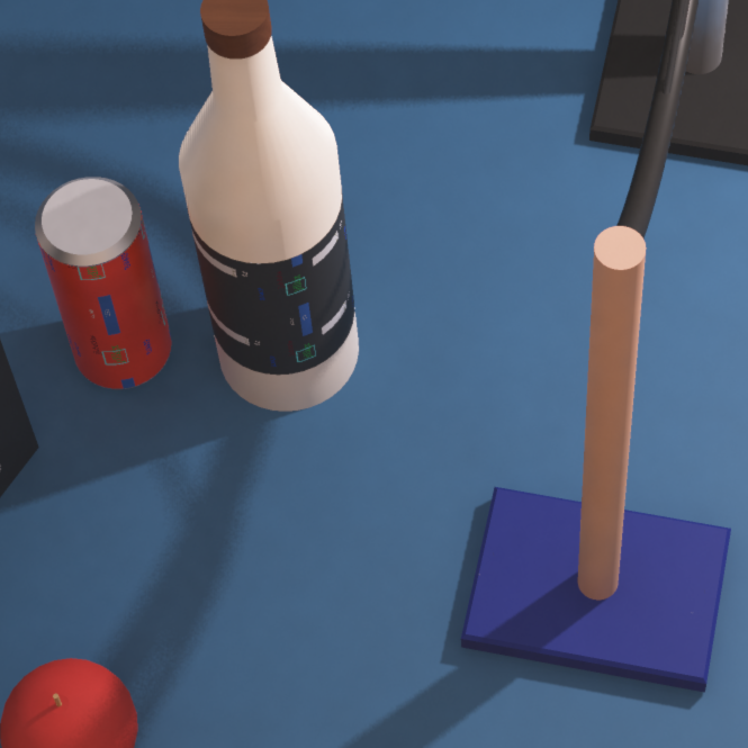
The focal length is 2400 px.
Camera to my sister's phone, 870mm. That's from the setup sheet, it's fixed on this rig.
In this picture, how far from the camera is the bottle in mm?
Approx. 1128mm.
